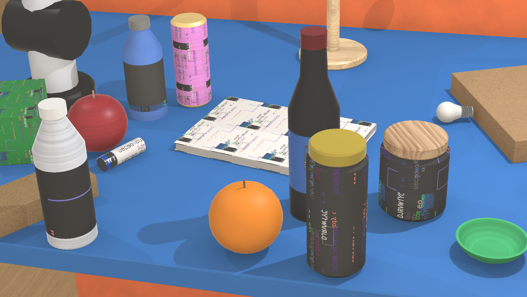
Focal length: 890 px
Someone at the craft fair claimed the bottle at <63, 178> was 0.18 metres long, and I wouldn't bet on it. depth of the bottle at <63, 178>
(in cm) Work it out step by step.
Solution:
True size ≈ 17.8 cm
Edge pixels: (50, 98), (75, 248)
Apparent size = sqrt((75 - 50)^2 + (248 - 98)^2) = 152 px
Depth = focal length * true size / apparent size = 890 * 17.8 / 152 = 104.2 cm
